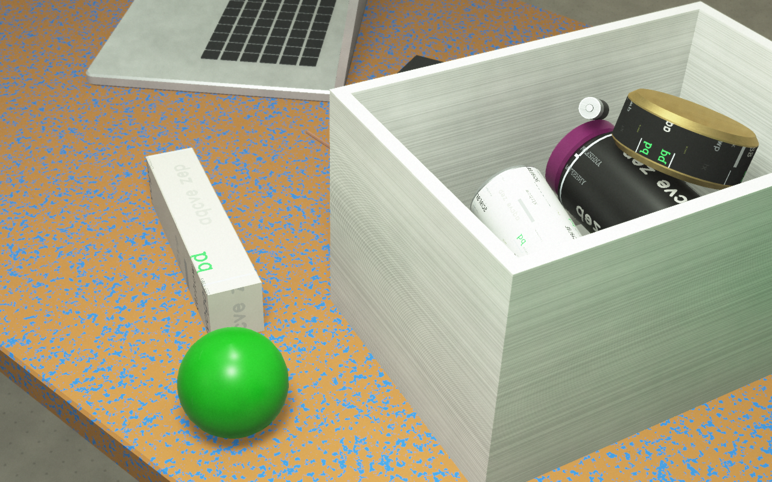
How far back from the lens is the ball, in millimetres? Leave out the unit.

598

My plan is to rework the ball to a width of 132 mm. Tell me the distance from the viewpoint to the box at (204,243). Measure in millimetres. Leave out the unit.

720

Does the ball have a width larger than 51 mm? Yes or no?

yes

